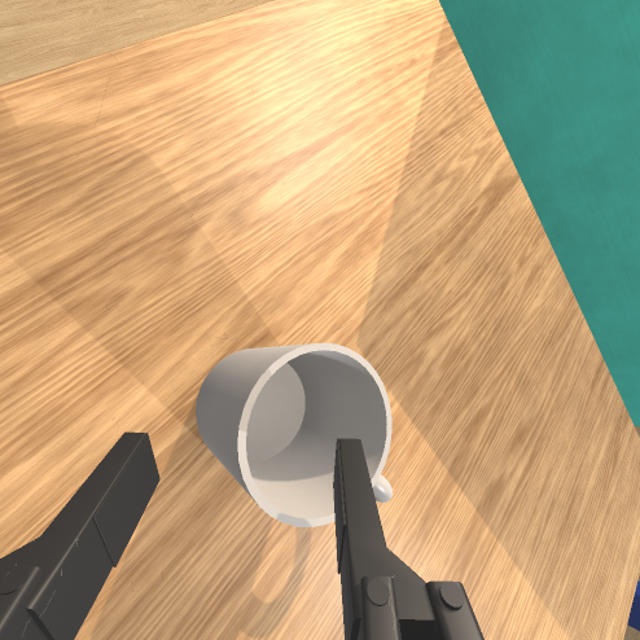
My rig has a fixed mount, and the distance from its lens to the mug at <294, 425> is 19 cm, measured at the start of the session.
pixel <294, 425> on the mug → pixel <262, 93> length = 20.5 cm
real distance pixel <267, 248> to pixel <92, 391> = 11.8 cm
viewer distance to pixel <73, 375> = 14.1 cm
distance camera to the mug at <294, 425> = 19 cm
